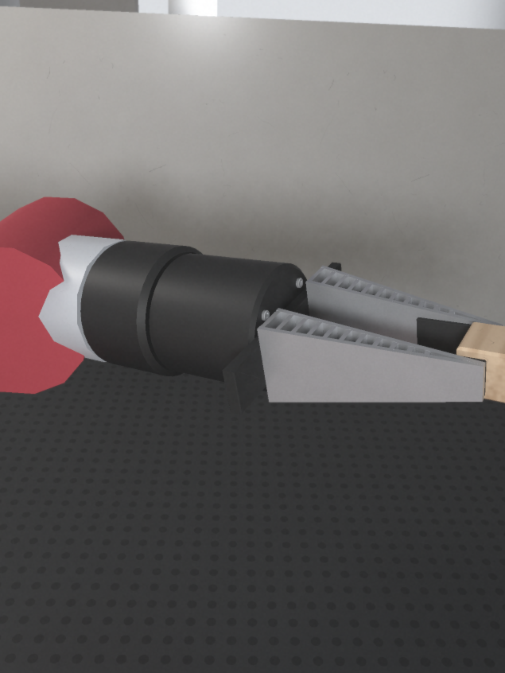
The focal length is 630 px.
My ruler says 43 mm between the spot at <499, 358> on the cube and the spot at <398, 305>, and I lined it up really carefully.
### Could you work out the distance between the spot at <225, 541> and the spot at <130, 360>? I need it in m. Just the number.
0.209

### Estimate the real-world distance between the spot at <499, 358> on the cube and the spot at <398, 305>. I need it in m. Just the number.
0.043

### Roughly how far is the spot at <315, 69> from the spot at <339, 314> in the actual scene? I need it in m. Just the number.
0.405

